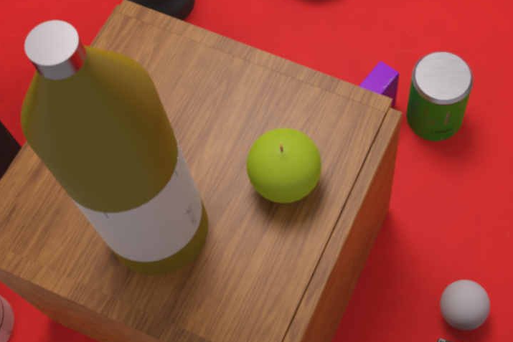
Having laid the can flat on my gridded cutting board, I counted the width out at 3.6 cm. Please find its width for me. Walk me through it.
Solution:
Physical size = 3.6 cm (your figure)
So the width is 3.6 cm.
